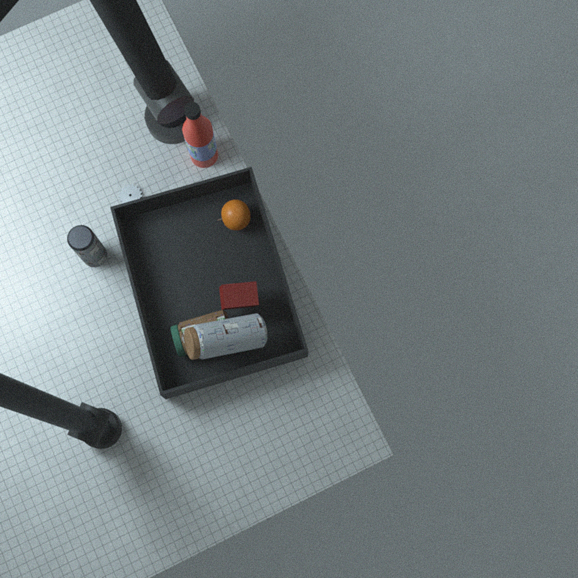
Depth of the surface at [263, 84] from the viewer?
9.2 ft
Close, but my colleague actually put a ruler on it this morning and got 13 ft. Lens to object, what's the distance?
13 ft
